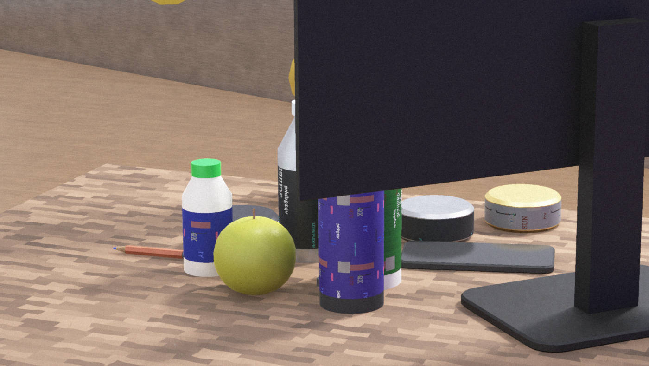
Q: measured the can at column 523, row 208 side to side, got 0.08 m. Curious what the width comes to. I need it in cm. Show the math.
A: True size ~ 8.0 cm, as given
There's nothing to calculate: the width is 8.0 cm.
